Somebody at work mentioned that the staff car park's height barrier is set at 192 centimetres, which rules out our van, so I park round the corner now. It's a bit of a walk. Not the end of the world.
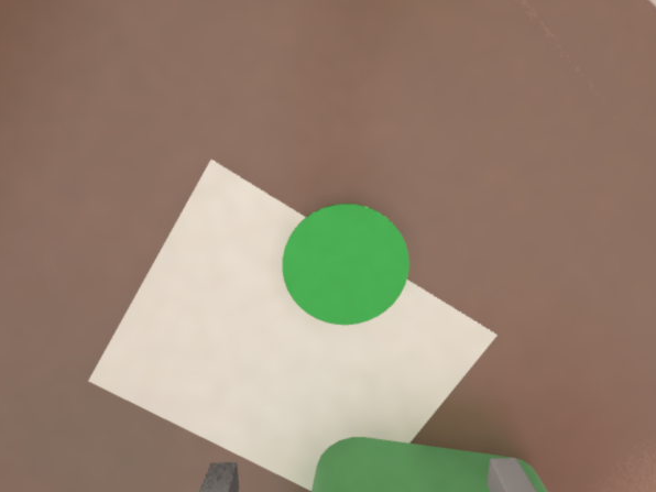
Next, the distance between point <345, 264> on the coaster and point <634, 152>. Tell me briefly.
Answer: Roughly 21.7 centimetres in a straight line.
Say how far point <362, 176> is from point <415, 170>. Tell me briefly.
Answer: approx 3.7 centimetres
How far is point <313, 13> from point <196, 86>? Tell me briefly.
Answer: 8.9 centimetres or so.
